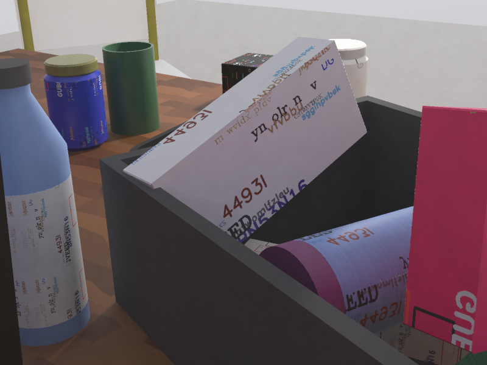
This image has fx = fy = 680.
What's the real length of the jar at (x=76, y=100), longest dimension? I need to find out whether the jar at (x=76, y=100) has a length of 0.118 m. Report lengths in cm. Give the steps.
Depth: about 84.8 cm
Endpoints: (69, 54), (80, 150)
Apparent span = sqrt((80 - 69)^2 + (150 - 54)^2) = 97 px
Real span = depth * apparent span / focal length = 84.8 * 97 / 680 = 12.1 cm
